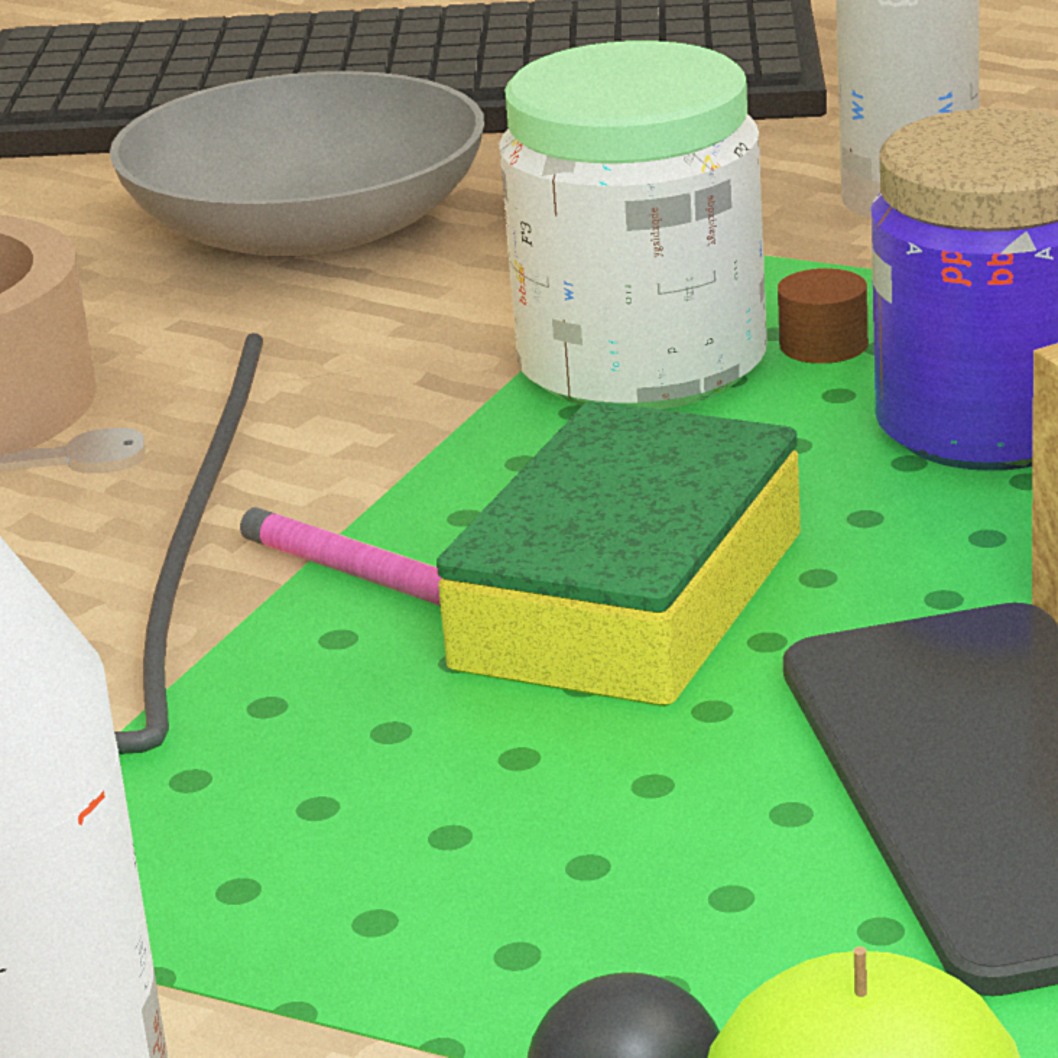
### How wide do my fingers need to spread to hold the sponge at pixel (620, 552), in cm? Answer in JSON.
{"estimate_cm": 9}

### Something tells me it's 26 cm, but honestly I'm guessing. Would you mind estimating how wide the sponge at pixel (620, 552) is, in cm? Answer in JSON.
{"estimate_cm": 9}

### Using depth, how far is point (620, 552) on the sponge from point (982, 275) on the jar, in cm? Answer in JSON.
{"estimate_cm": 15}

